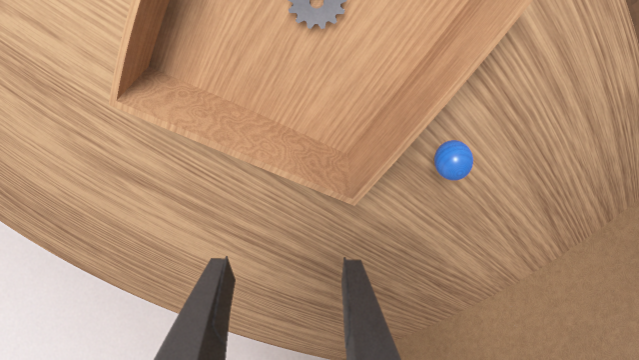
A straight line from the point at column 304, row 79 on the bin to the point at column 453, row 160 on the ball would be 6 inches long.
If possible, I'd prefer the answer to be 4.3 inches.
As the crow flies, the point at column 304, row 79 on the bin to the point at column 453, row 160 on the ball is 6 inches.
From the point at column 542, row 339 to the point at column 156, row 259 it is 25.7 inches.
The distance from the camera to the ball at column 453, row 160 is 11.4 inches.
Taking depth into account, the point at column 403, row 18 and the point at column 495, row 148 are 7 inches apart.
